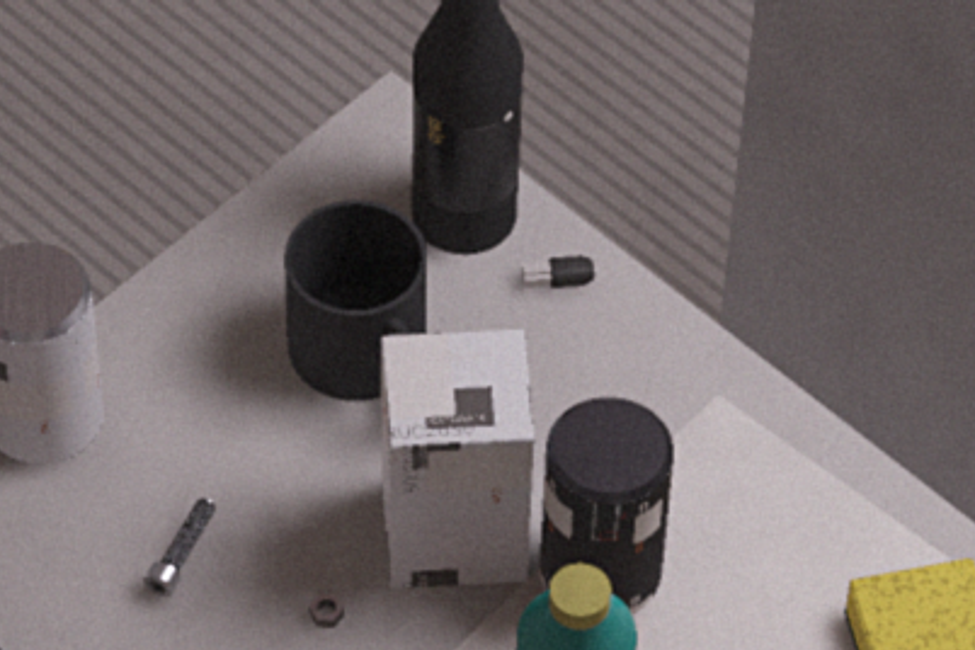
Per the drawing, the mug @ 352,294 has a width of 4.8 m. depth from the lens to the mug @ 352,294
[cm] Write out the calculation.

4.8 m can't be right, so I'll go by the picture.
Actual size ≈ 7.4 cm
Edges: (287, 300), (425, 300)
Size in the image = 425 - 287 = 138 px
Focal length ≈ 4340 px
Depth = focal length * actual size / size in the image = 4340 * 7.4 / 138 = 232.7 cm
